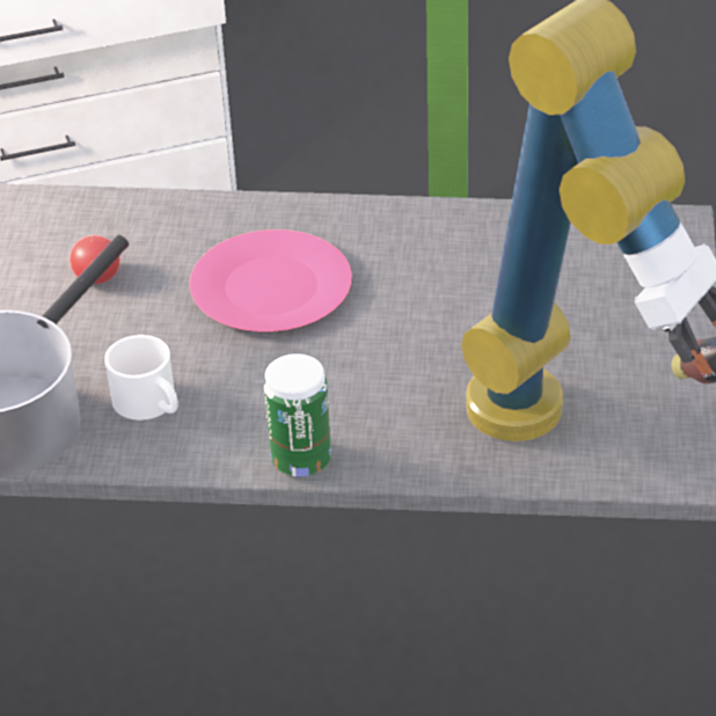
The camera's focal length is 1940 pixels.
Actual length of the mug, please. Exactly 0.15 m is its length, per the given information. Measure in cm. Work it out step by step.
Real size = 15.0 cm (from the question)
So the length is 15.0 cm.
